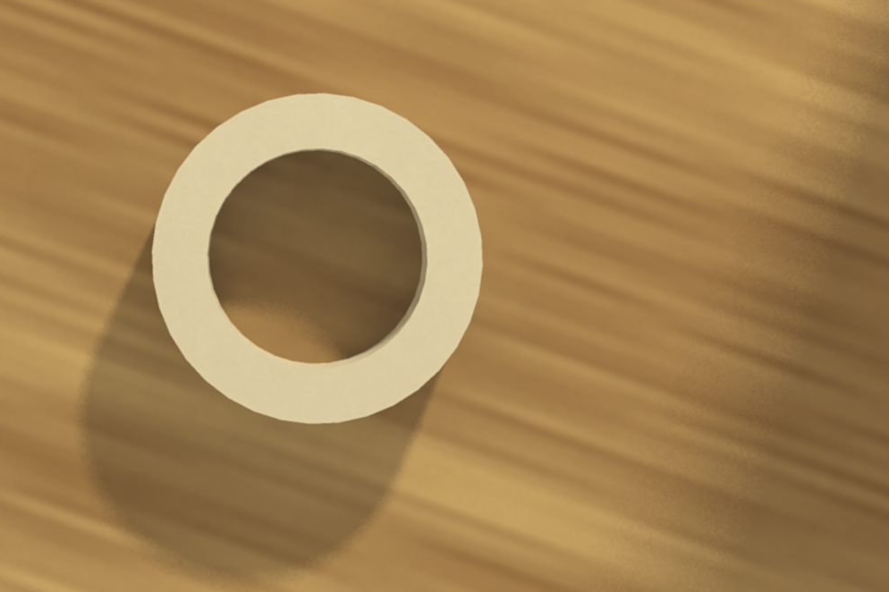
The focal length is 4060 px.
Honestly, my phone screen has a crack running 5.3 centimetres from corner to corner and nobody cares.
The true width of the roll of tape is 4.8 centimetres.
